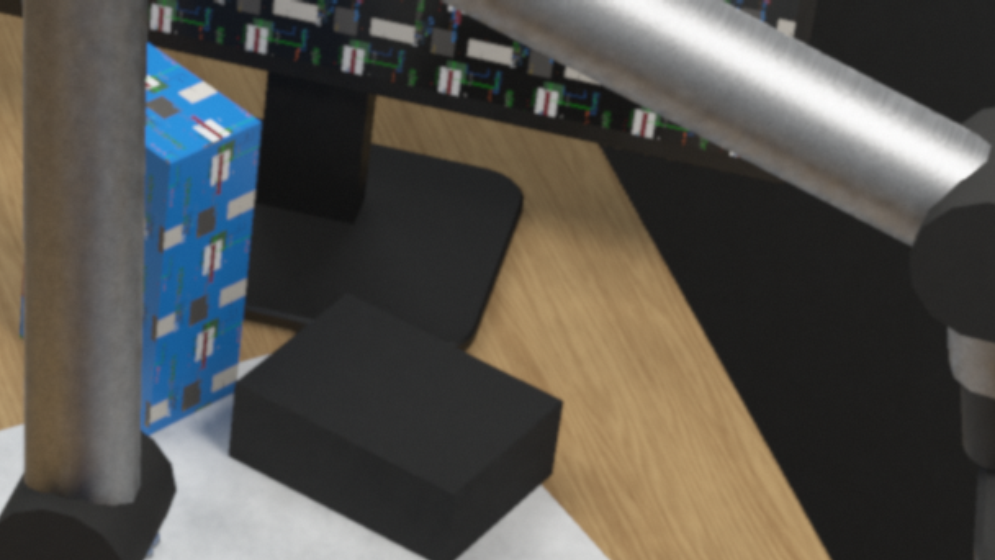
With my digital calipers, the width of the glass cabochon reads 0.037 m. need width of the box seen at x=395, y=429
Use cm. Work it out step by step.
Distance ~ 224.2 cm
Endpoints: (263, 360), (526, 496)
Size in the image = sqrt((526 - 263)**2 + (496 - 360)**2) = 296 px
Focal length ~ 4470 px
Real size = distance * size in the image / focal length = 224.2 * 296 / 4470 = 14.8 cm
